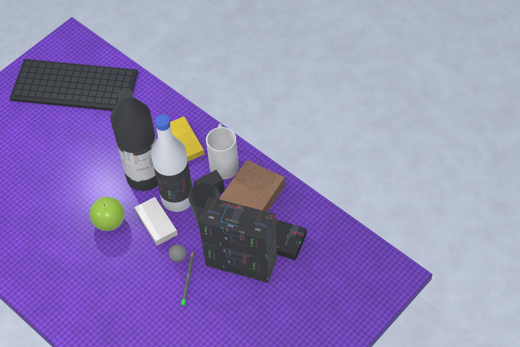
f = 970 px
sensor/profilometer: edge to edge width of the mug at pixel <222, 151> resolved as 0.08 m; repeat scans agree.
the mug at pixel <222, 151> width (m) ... 0.08
